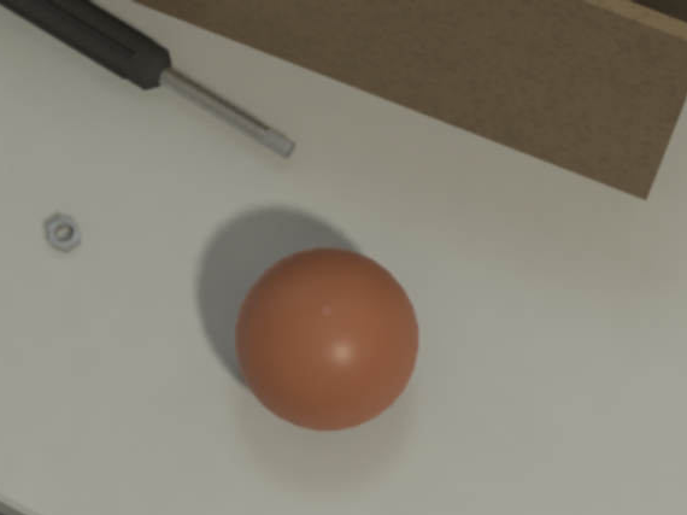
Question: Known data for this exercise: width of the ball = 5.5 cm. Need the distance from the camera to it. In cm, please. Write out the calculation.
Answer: Real size ≈ 5.5 cm (as stated)
Edge pixels: (235, 338), (417, 338)
Size in the image = 417 - 235 = 182 px
Focal length ≈ 2210 px
Distance from the camera = focal length * real size / size in the image = 2210 * 5.5 / 182 = 66.8 cm
